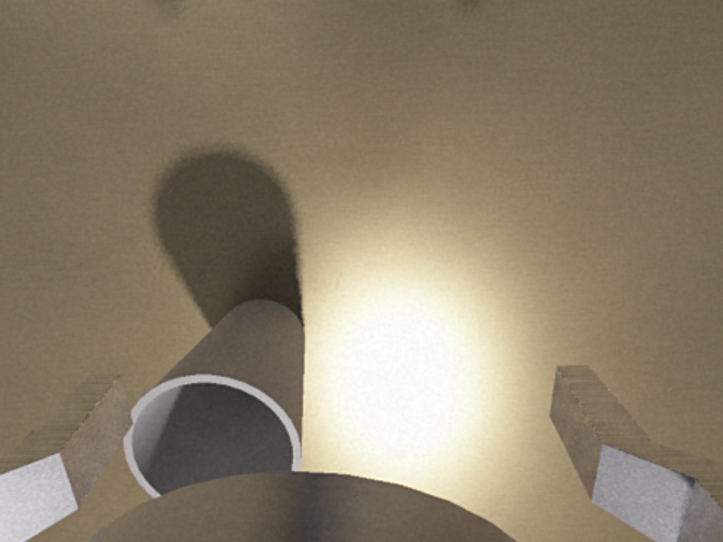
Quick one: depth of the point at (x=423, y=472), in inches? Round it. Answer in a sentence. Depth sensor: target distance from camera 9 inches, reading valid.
The camera is 9 inches from the point at (x=423, y=472).
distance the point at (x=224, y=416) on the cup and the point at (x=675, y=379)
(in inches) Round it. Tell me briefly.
Straight line: 7 inches.
